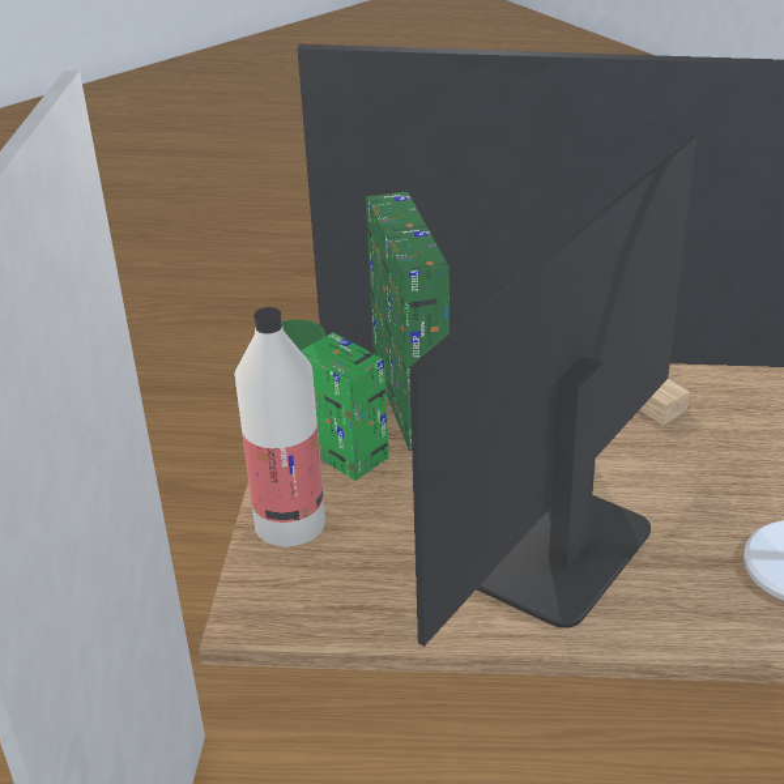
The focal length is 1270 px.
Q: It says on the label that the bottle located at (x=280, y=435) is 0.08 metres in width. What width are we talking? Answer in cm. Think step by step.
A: Real span = 8.0 cm (as stated)
There's nothing to calculate: the width is 8.0 cm.
